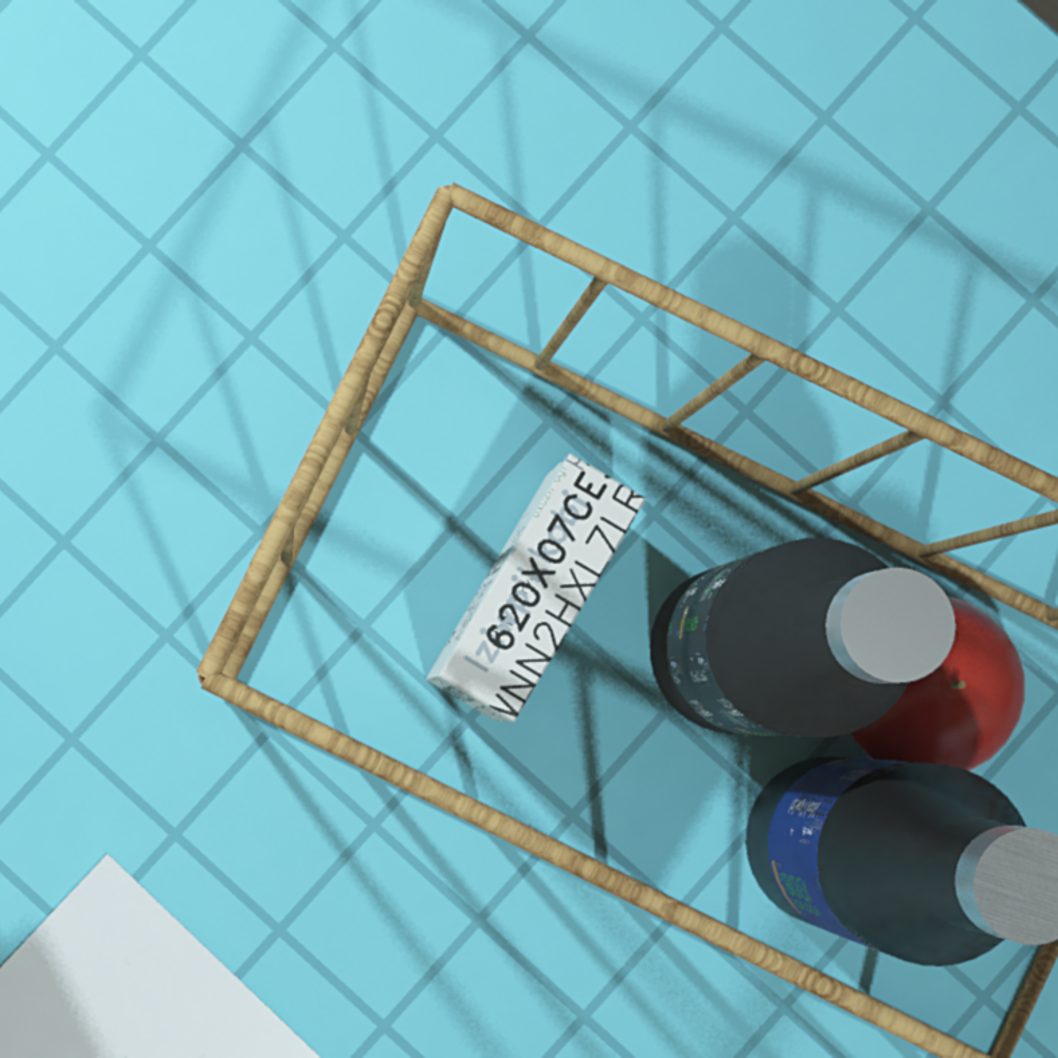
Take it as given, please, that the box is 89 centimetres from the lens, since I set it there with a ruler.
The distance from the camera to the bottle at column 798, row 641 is 77 centimetres.
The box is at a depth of 89 centimetres.
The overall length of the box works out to 10 centimetres.
